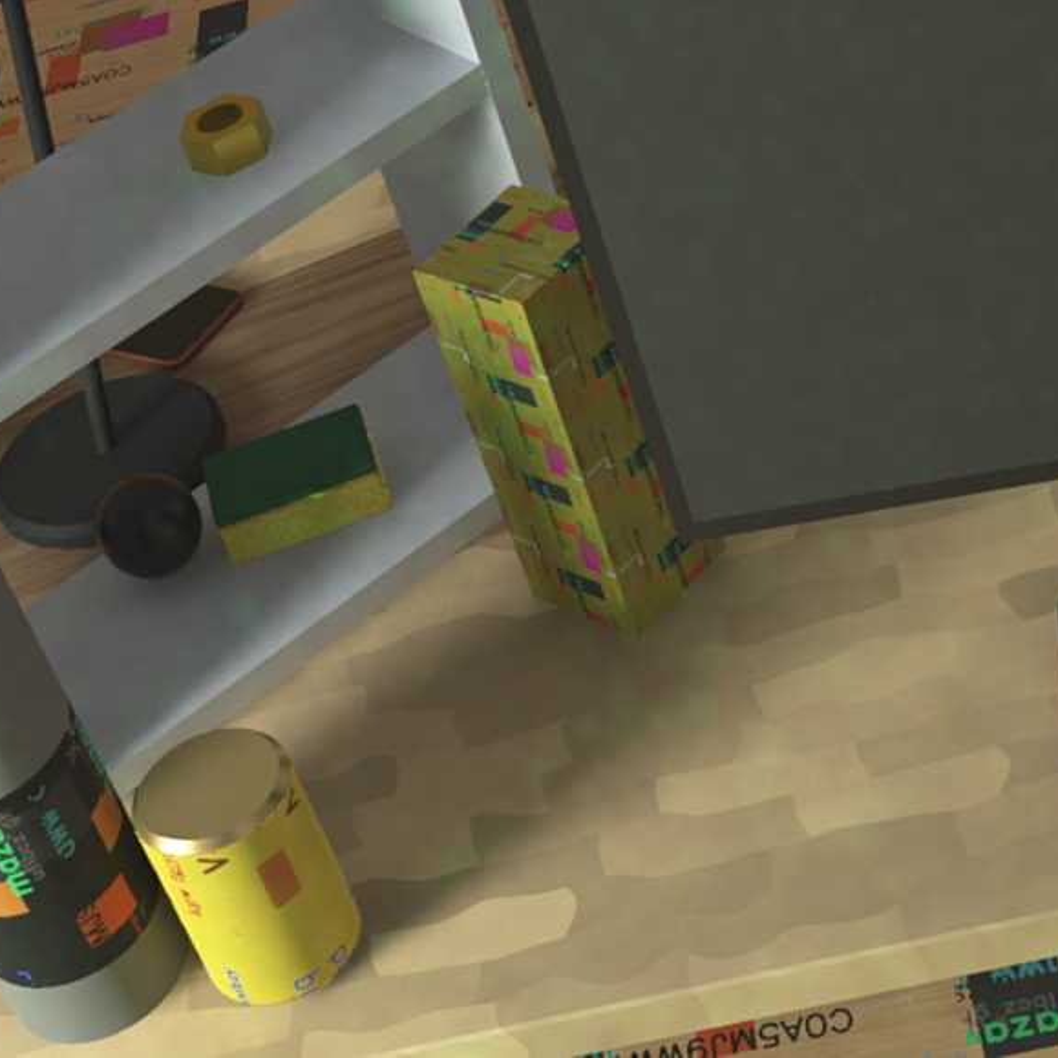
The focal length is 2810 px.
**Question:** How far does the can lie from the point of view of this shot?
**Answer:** 1.21 m

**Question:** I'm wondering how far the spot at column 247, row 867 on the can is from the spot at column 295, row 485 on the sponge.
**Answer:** 0.31 m

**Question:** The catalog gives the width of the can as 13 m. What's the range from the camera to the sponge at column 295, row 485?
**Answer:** 1.48 m

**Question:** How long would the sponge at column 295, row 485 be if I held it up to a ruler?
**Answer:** 0.09 m

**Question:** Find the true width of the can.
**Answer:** That 13 m doesn't fit this picture. I'd estimate 0.07 m.

